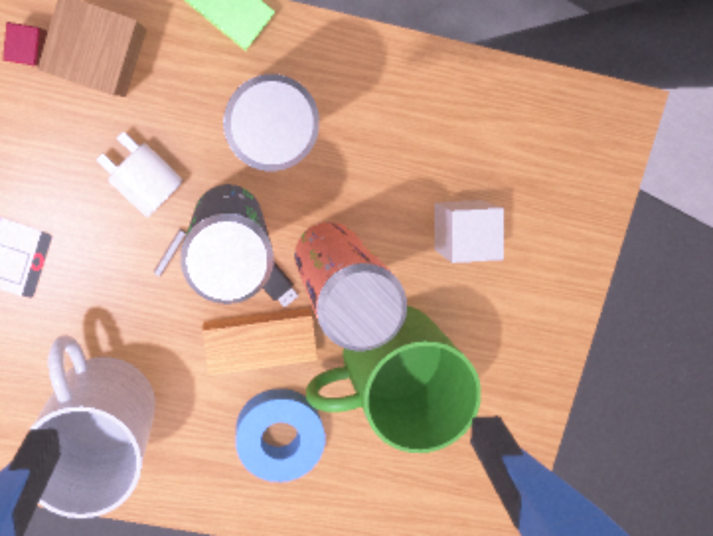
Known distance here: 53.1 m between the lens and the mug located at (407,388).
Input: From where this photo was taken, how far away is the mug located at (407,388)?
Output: I think there's been a mix-up: it looks like 53.1 cm, not 53.1 m.
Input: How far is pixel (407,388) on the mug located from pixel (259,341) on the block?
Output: 13.3 cm
